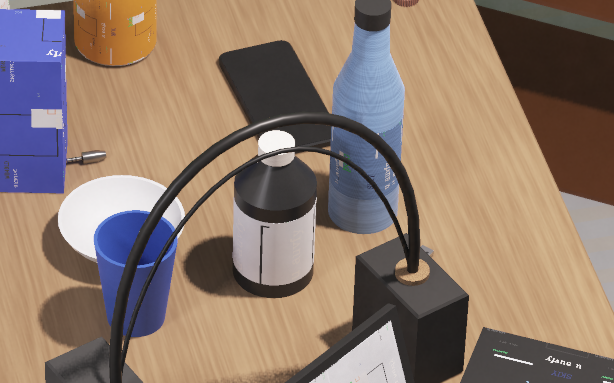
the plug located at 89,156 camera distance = 3.3 meters
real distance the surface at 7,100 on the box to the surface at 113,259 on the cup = 0.17 meters
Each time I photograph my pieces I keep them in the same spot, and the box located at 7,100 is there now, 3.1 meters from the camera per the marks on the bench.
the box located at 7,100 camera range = 3.1 meters
